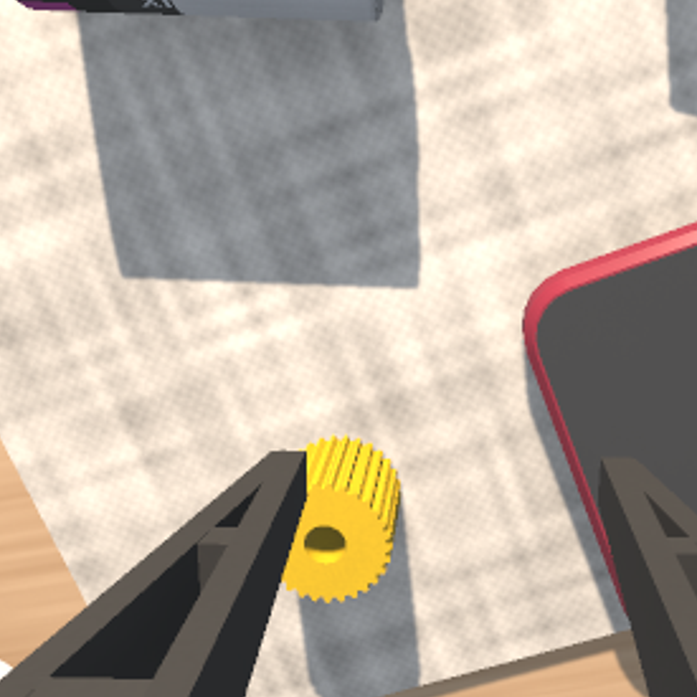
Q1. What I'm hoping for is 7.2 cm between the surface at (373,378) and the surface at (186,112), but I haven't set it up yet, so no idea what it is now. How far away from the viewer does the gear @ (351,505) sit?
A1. 14.3 cm

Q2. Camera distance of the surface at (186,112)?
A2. 14.5 cm

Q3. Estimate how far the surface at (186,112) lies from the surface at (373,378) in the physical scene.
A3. 5.4 cm

